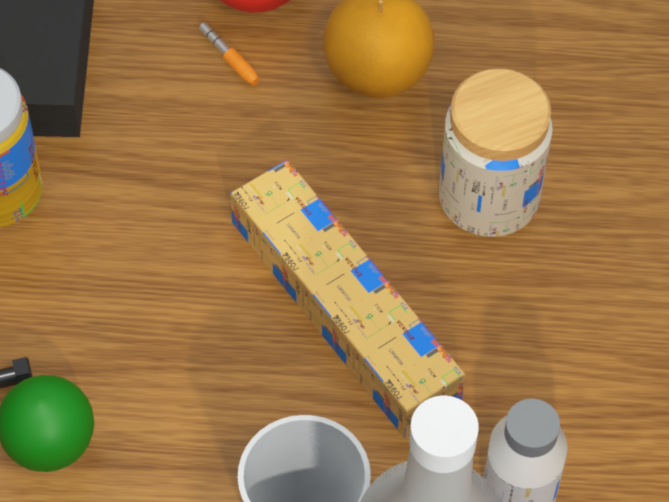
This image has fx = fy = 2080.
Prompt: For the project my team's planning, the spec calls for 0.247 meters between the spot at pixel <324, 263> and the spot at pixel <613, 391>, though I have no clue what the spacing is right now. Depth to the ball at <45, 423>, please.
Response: 1.2 meters

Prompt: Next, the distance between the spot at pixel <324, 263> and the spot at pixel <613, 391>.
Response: 0.193 meters

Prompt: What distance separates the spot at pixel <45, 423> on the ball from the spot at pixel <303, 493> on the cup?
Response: 0.154 meters

